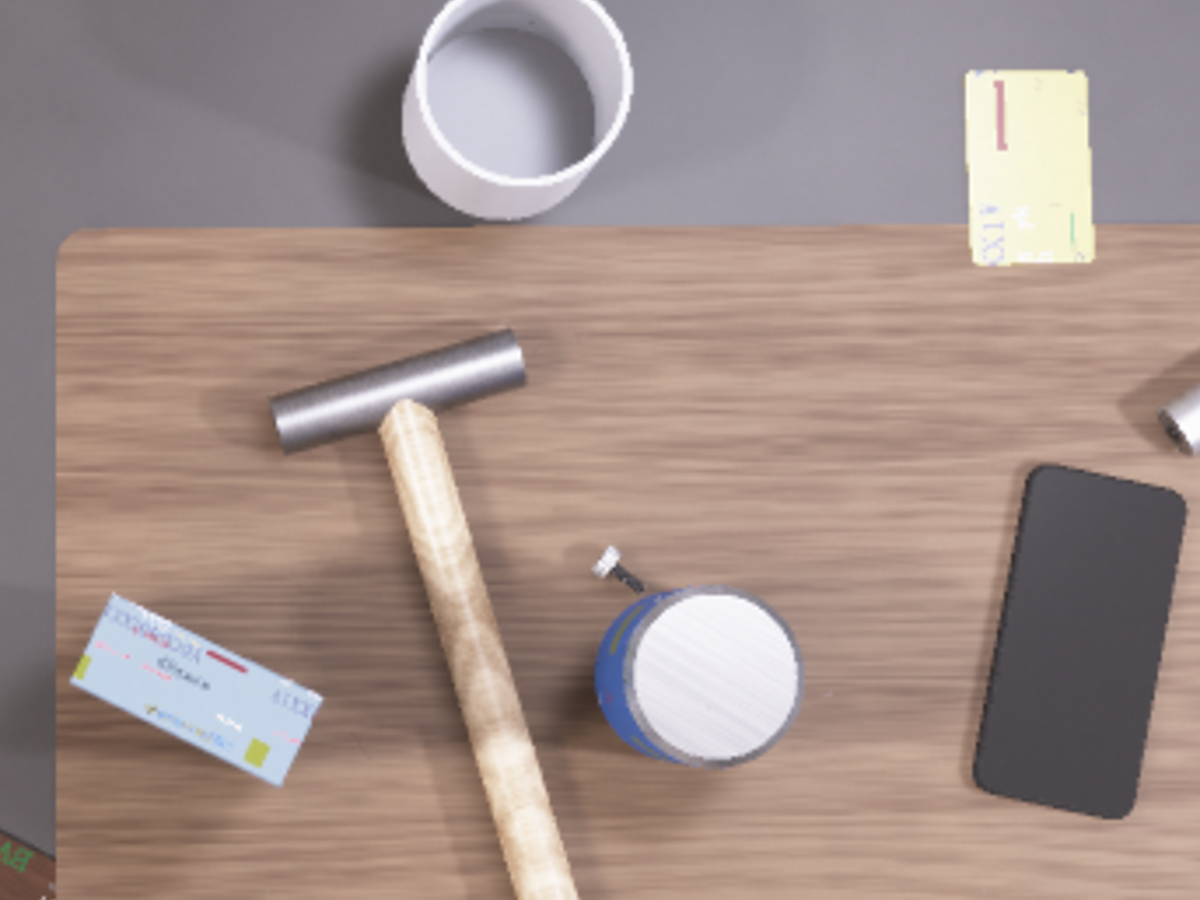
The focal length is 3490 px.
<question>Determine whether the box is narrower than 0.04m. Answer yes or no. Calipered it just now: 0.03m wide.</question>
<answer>Yes</answer>
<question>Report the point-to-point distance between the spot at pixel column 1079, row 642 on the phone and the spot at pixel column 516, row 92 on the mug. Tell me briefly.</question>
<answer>Straight line: 0.27m.</answer>
